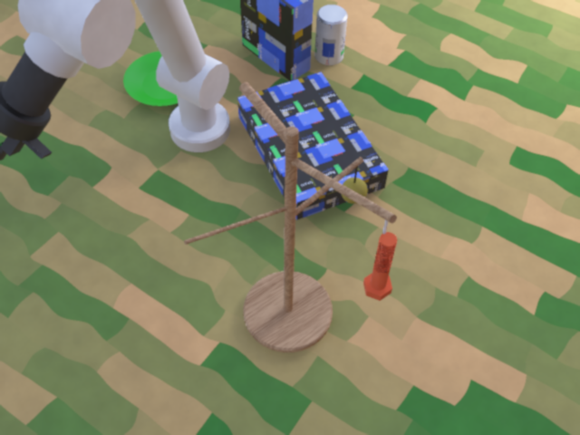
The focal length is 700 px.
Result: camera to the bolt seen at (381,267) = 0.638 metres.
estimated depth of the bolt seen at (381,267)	0.638 metres
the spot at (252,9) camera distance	1.203 metres
